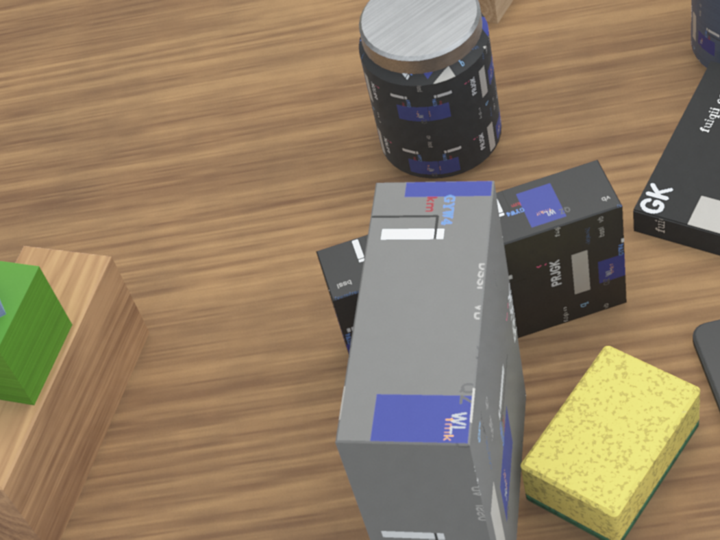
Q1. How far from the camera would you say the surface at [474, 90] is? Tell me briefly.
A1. The surface at [474, 90] sits about 891 millimeters away.

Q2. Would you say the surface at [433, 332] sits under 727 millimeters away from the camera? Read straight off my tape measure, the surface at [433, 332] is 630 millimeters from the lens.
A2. Yes.

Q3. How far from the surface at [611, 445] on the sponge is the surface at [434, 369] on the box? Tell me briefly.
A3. It comes to 178 millimeters.

